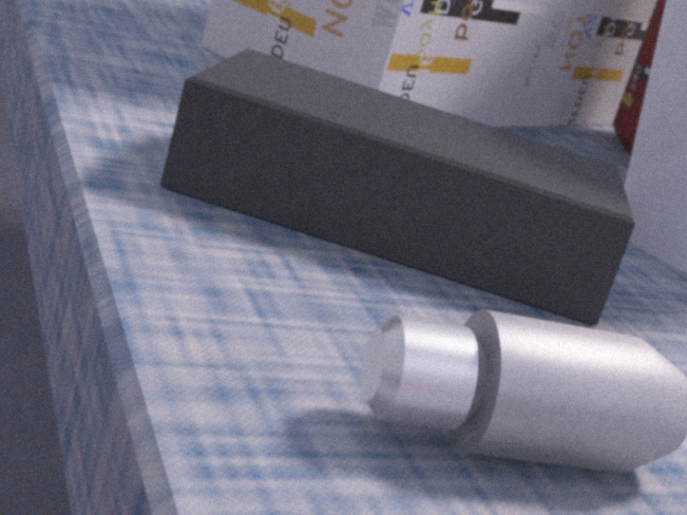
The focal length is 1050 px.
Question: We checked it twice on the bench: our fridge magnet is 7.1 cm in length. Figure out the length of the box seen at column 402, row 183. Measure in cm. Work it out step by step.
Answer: Depth ≈ 19.4 cm
Opposite edges: (178, 109), (624, 252)
Span in the image = sqrt((624 - 178)^2 + (252 - 109)^2) = 468 px
True span = depth * span in the image / focal length = 19.4 * 468 / 1050 = 8.6 cm
